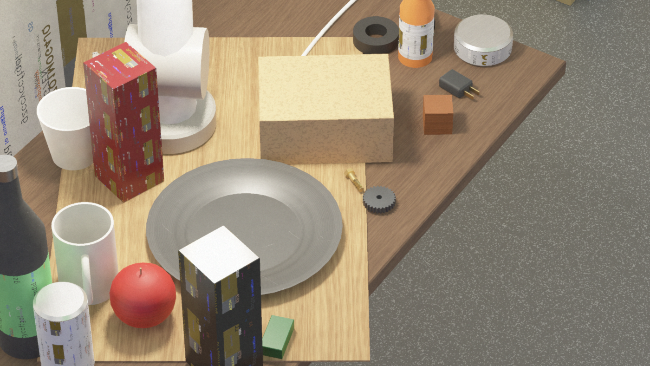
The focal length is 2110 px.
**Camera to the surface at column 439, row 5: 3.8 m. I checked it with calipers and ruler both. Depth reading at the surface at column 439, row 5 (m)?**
3.8 m.

